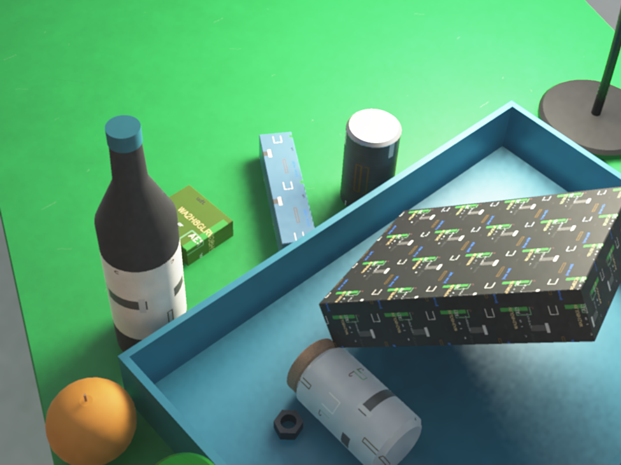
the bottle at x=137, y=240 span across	7.4 centimeters
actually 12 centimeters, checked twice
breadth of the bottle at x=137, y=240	12 centimeters
